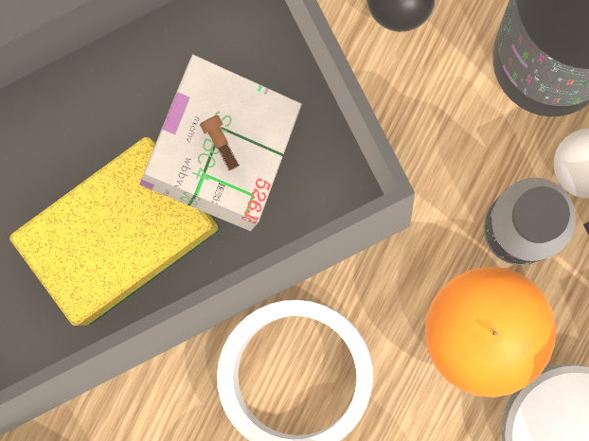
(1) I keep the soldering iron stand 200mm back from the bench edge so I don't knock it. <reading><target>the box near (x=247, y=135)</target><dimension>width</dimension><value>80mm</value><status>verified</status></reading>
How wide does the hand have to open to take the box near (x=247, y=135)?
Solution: The answer is 80mm.
